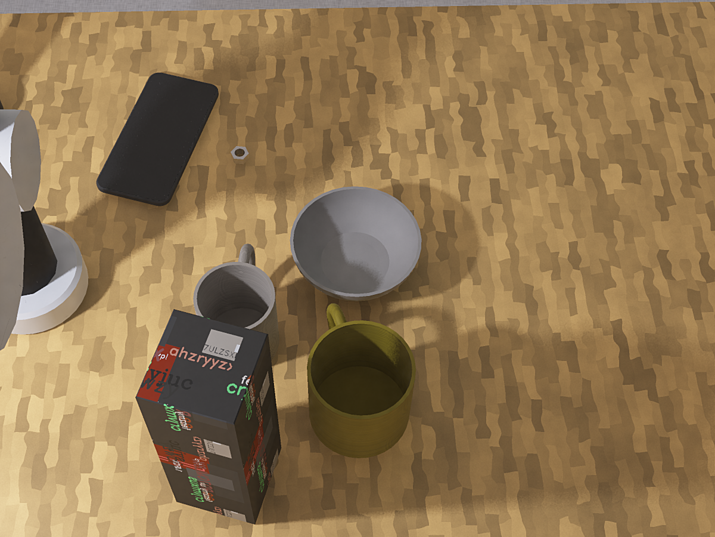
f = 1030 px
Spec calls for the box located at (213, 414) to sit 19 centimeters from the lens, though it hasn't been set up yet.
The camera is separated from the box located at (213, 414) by 67.5 centimeters.
